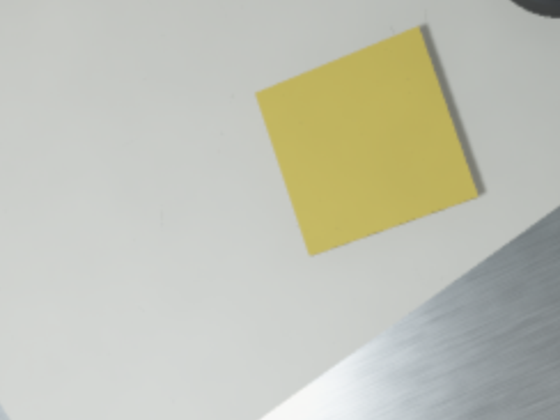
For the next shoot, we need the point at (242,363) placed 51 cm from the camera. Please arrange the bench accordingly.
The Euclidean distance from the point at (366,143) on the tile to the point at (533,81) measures 10 cm.
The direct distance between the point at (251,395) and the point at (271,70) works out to 20 cm.
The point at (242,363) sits 41 cm from the camera.
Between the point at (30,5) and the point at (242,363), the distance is 27 cm.
